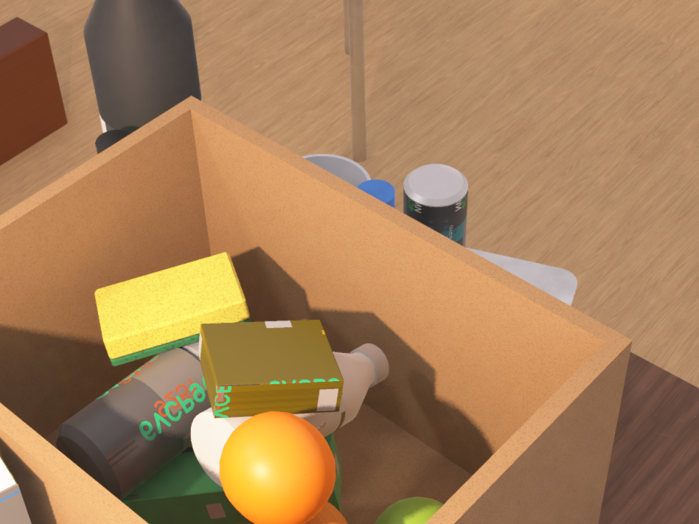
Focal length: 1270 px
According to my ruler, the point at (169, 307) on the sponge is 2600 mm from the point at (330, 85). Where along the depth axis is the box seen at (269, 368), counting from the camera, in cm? 112.9
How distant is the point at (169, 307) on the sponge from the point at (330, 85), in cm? 260
